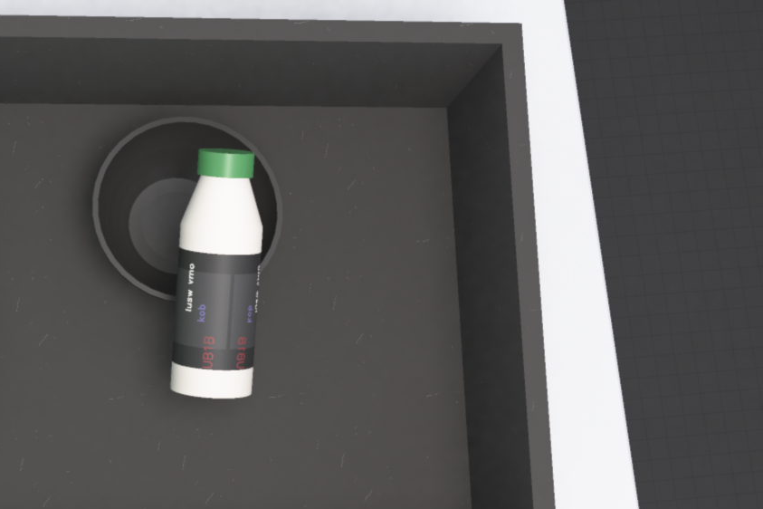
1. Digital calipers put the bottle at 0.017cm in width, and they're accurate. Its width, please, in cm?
About 4cm, going by the photo. Is 0.017cm a typo?
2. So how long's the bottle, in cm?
13cm
